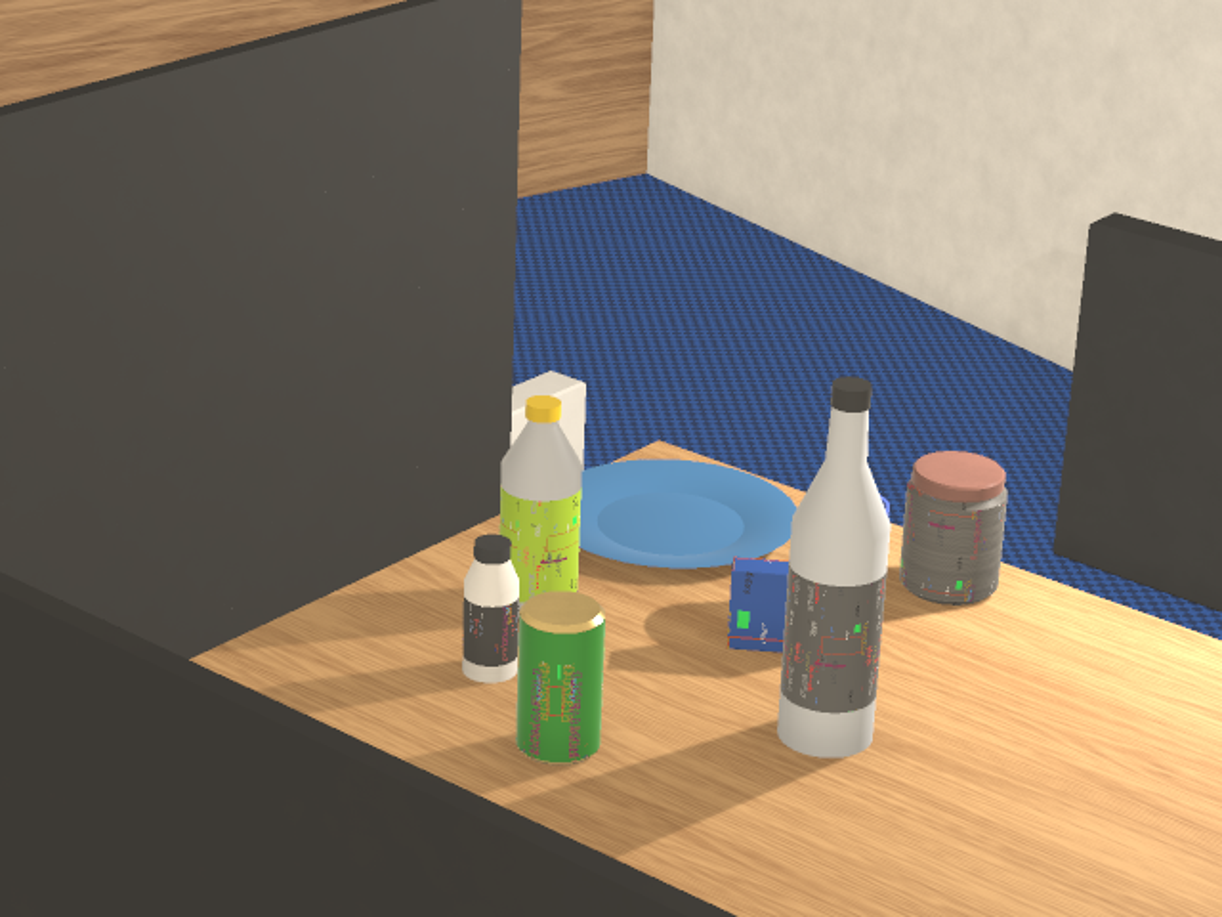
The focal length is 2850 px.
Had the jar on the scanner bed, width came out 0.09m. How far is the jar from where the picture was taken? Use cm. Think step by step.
Actual size ≈ 9.0 cm (from the question)
Edge pixels: (903, 523), (1004, 533)
Apparent size = √((1004 − 903)² + (533 − 523)²) = 101 px
Distance from the camera = focal length × actual size ÷ apparent size = 2850 × 9.0 ÷ 101 = 254.0 cm
